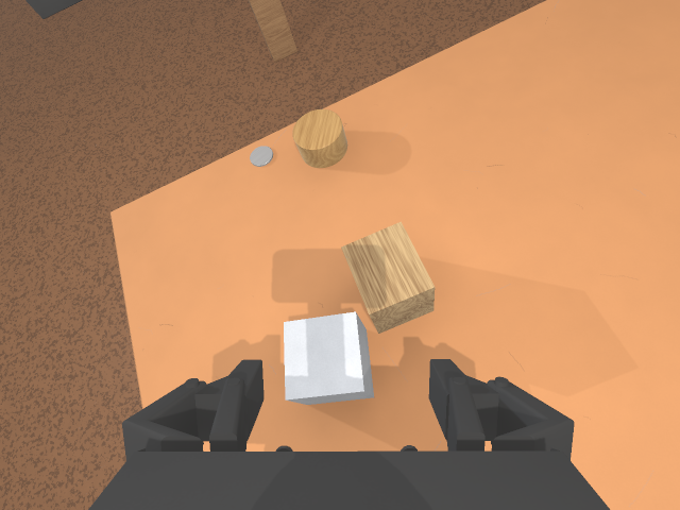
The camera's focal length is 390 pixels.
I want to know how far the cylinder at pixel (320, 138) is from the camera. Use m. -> 0.303
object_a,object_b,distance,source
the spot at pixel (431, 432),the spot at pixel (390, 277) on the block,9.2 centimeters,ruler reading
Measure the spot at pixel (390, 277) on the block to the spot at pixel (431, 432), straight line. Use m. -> 0.092
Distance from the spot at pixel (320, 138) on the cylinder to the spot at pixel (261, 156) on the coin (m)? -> 0.061
